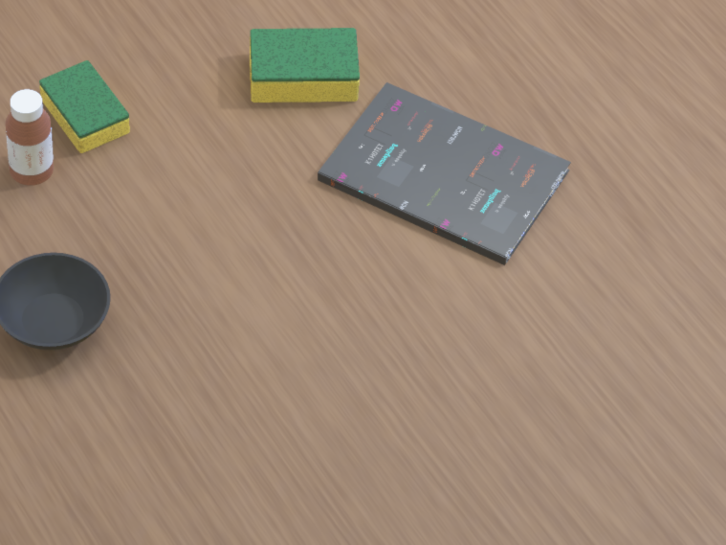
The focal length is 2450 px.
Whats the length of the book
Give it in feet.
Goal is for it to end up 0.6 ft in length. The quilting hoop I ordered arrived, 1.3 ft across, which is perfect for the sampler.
0.7 ft
